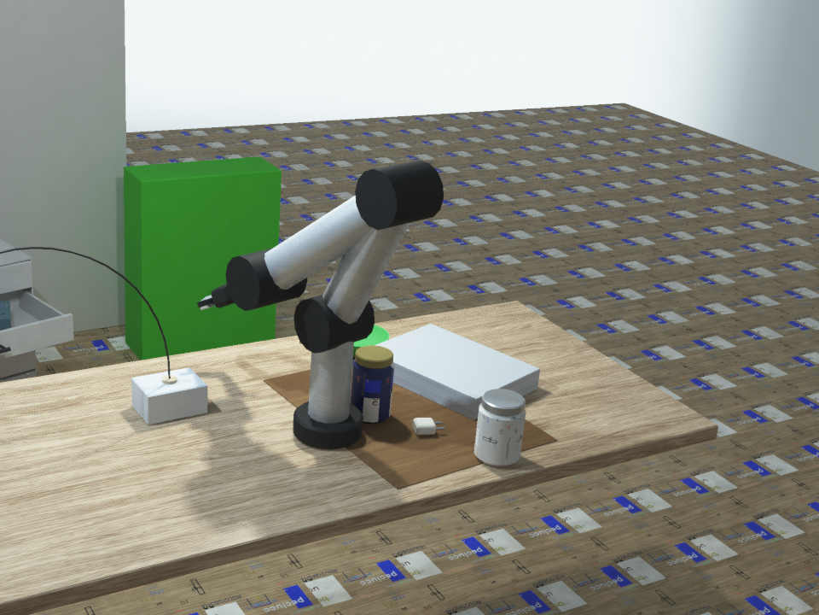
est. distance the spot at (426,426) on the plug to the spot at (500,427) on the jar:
0.15 m
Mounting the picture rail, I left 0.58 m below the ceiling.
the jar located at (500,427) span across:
0.07 m
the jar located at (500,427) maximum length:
0.12 m
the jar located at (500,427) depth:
1.8 m
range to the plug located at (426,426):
1.9 m
